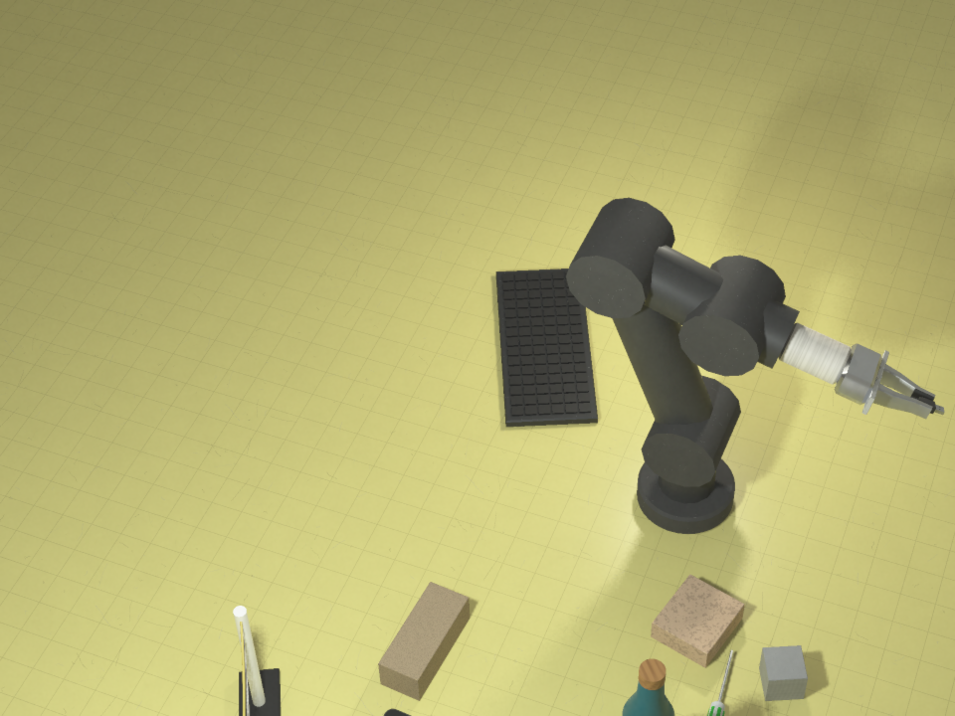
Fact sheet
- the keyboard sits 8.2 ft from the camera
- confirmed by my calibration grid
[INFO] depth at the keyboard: 8.2 ft
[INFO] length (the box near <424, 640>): 0.5 ft
